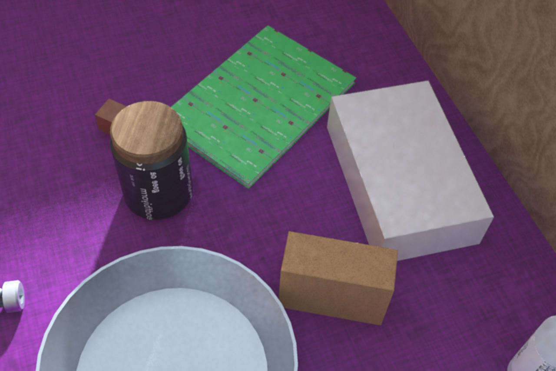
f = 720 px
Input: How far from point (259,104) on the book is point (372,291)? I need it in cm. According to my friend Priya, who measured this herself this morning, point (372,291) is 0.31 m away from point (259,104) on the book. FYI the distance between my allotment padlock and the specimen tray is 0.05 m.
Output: Straight line: 31cm.
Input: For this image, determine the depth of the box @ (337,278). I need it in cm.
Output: The depth is 67.5cm.
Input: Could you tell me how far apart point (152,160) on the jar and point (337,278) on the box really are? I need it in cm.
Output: 21.5cm
